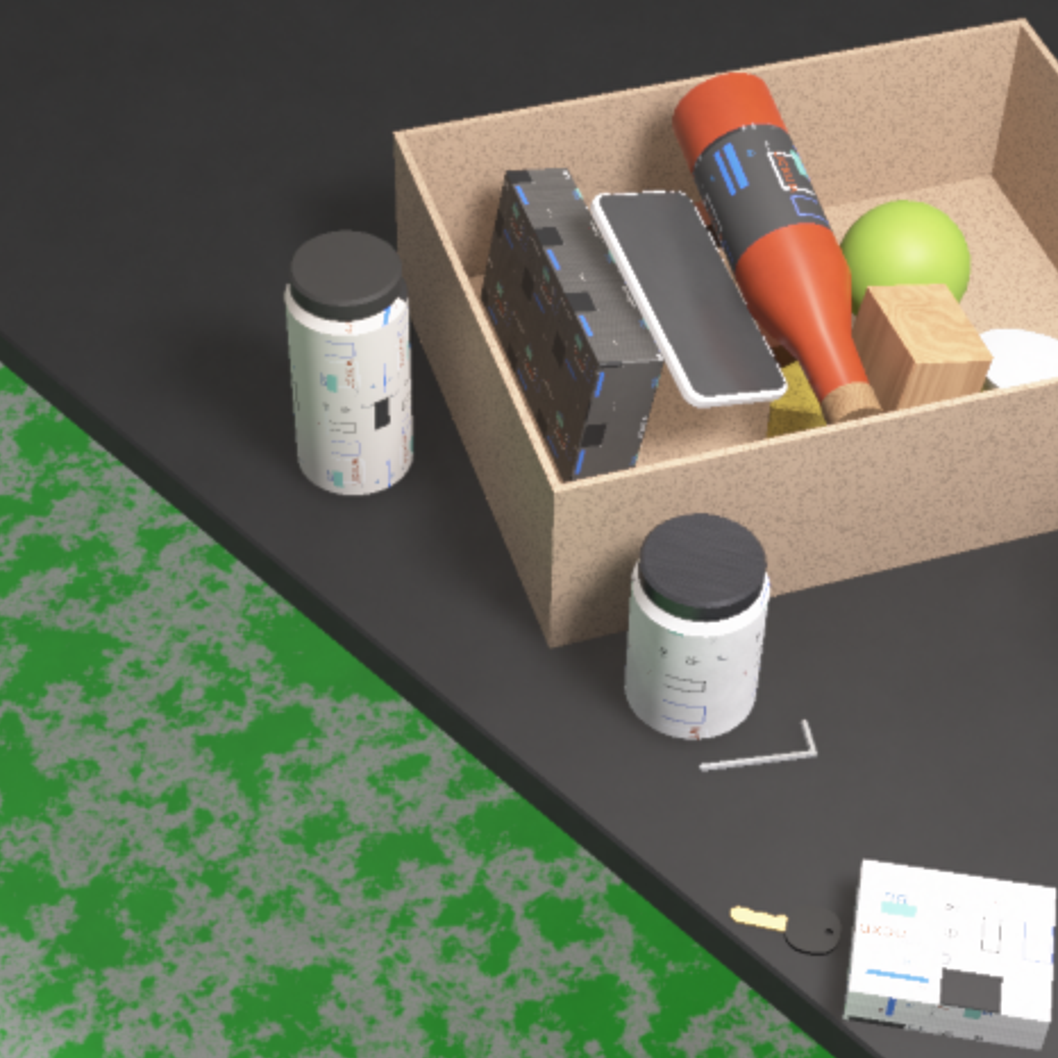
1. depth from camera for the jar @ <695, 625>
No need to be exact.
about 119 centimetres
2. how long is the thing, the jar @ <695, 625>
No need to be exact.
about 12 centimetres
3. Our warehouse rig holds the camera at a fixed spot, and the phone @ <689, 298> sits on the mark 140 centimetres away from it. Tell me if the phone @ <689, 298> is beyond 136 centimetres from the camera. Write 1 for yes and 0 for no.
1
